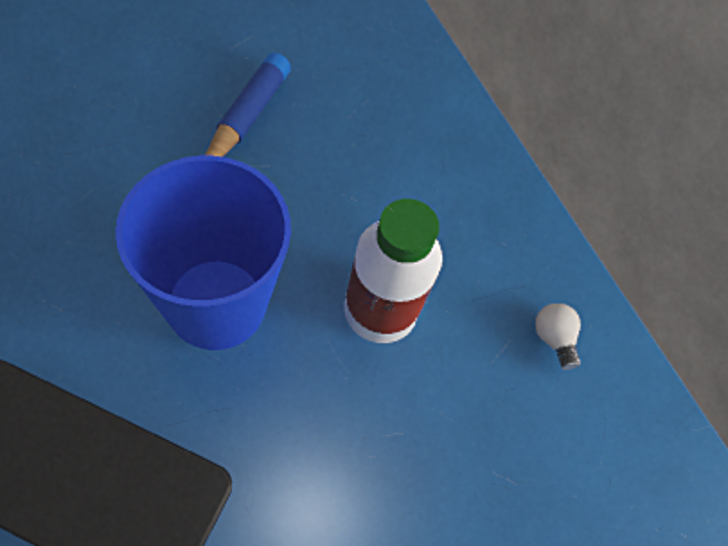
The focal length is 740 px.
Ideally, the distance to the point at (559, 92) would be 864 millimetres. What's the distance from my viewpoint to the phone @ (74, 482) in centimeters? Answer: 38.3 centimeters.
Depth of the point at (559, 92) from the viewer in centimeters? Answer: 106.8 centimeters.
